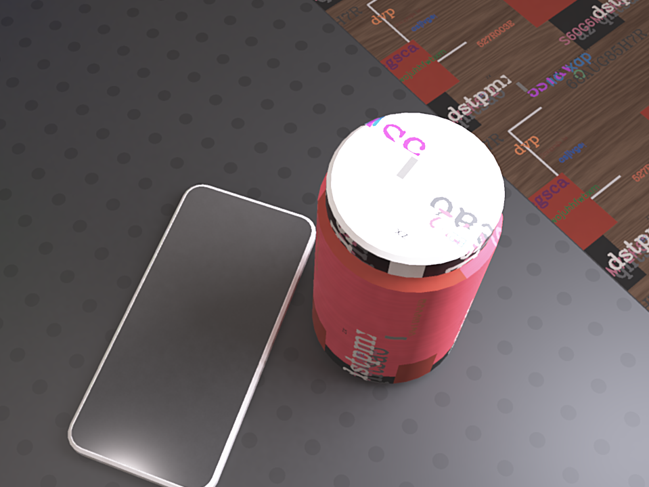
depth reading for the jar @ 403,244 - 33.8 cm
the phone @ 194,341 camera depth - 45 cm
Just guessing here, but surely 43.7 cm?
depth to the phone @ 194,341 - 45 cm
